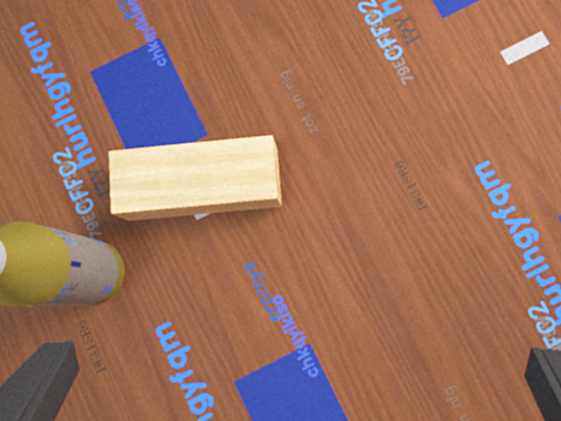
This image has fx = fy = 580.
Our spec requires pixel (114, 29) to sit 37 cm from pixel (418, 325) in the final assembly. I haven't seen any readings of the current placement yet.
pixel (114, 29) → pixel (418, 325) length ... 37.3 cm
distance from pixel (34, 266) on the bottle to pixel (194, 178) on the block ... 14.2 cm
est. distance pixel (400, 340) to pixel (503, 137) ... 19.3 cm
